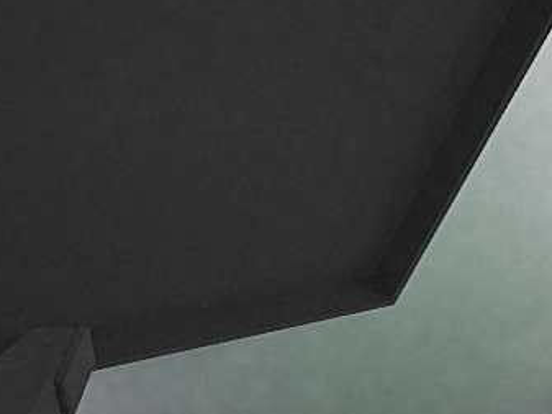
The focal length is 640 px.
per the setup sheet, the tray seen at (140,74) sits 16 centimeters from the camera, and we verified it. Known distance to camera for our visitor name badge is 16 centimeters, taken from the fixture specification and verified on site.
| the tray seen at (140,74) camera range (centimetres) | 16 |
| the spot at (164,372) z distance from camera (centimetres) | 26.5 |
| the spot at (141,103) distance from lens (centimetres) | 16.6 |
